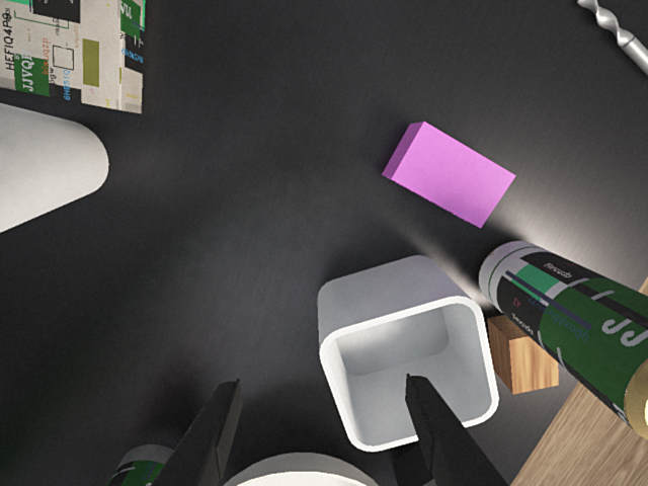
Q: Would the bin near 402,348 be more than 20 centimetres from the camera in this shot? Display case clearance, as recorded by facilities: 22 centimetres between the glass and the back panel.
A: yes
